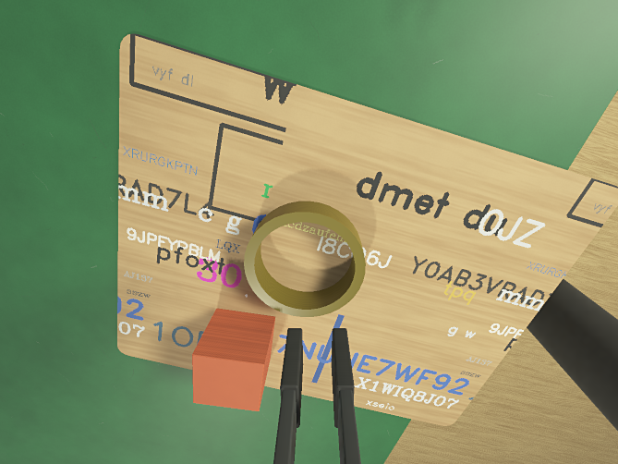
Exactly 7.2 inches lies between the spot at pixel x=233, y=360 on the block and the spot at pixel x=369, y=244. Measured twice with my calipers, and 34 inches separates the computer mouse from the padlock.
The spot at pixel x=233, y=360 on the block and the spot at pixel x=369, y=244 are 7.2 inches apart.
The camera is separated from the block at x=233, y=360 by 11.7 inches.
